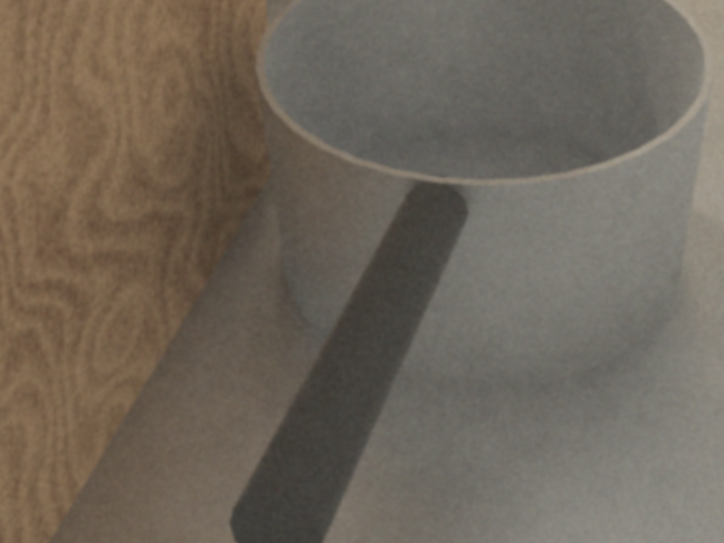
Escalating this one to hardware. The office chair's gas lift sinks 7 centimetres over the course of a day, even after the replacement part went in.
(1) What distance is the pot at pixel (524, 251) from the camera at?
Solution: 46.1 centimetres
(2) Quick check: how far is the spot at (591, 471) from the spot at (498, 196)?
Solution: 10.4 centimetres
